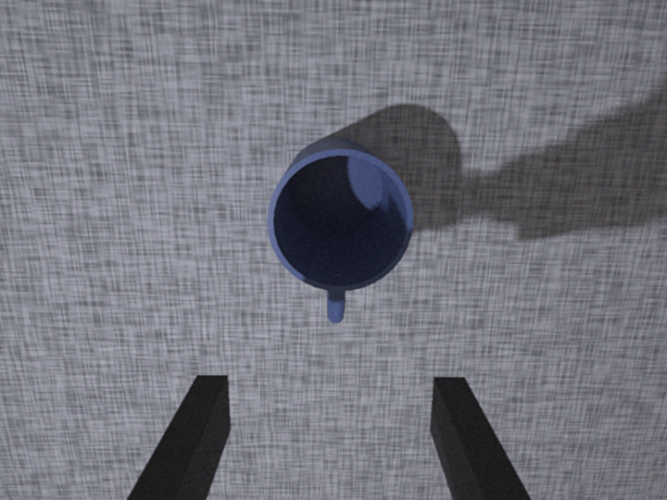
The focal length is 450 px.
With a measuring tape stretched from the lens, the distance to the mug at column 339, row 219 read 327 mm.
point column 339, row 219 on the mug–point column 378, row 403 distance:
162 mm
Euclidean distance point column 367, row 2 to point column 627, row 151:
210 mm
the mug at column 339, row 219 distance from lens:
327 mm
